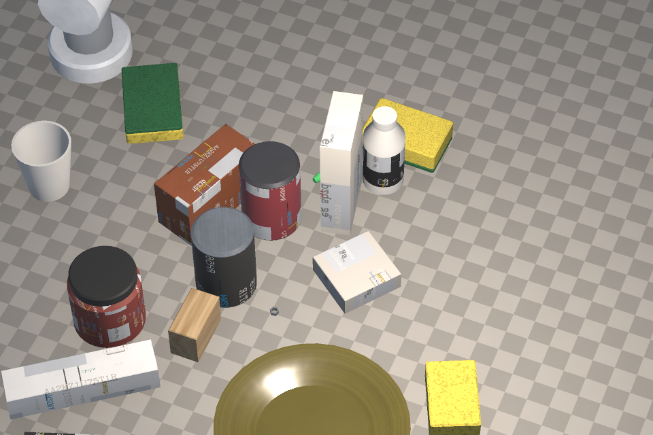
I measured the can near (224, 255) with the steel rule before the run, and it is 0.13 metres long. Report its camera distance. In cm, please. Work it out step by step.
Actual size = 13.0 cm (given)
Endpoints: (221, 207), (227, 307)
Size in pixels = √((227 − 221)² + (307 − 207)²) = 100 px
Focal length ≈ 1990 px
Distance from the camera = focal length × actual size ÷ size in pixels = 1990 × 13.0 ÷ 100 = 258.7 cm
